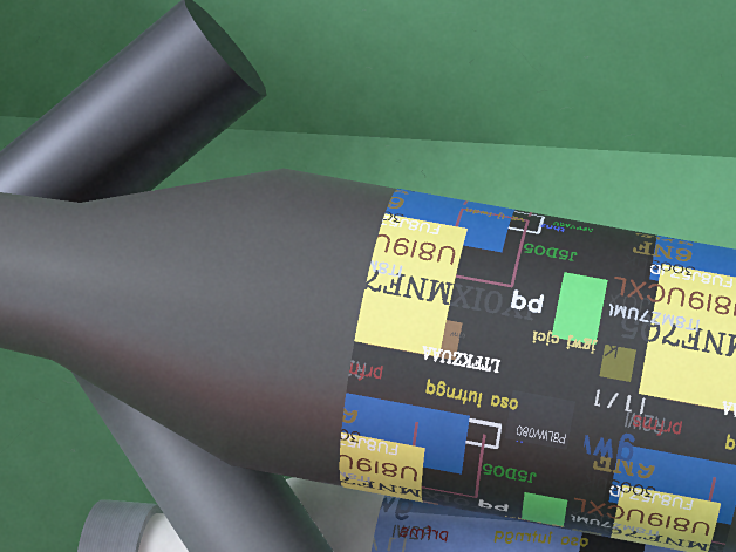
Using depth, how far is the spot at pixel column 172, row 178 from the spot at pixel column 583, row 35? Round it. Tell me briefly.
Estimated: 12 cm.
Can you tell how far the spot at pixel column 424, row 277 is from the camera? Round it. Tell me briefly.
It's roughly 43 cm from the lens.
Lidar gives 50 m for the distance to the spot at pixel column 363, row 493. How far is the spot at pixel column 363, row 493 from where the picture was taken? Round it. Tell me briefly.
I think there's been a mix-up: it looks like 50 cm, not 50 m.
